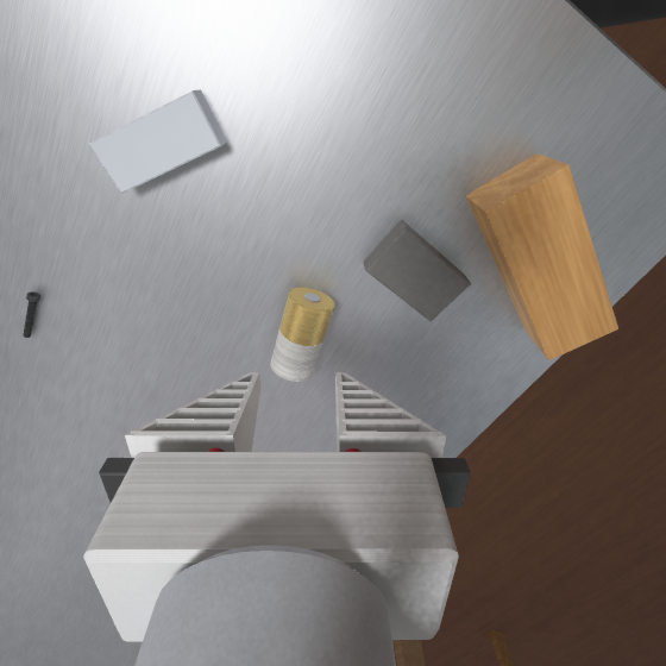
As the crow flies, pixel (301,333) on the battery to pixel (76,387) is 20.3 centimeters.
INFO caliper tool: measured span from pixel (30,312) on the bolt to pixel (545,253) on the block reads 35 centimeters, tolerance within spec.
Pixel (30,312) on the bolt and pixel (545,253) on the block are 35 centimeters apart.
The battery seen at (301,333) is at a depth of 28.6 centimeters.
